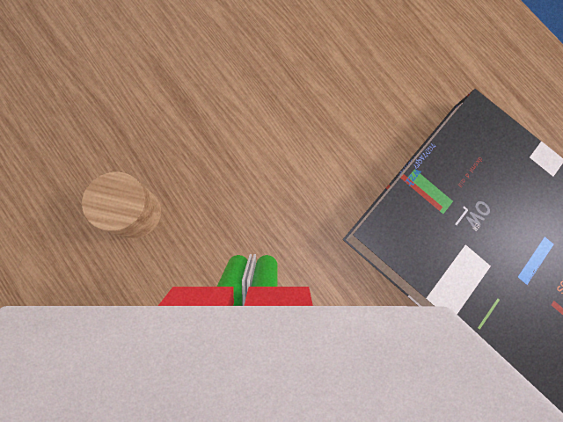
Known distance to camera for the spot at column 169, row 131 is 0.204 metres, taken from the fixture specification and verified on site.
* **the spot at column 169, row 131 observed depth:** 0.204 metres.
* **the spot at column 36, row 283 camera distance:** 0.18 metres.
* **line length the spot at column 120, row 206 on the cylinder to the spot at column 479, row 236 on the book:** 0.189 metres.
